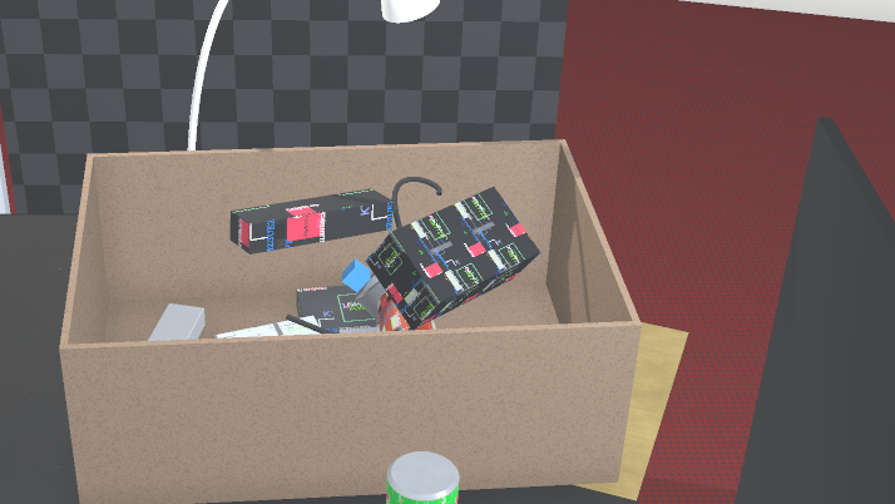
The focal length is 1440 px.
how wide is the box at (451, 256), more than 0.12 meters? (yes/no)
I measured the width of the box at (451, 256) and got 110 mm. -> No.
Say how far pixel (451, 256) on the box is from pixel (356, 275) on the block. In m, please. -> 0.23 meters.
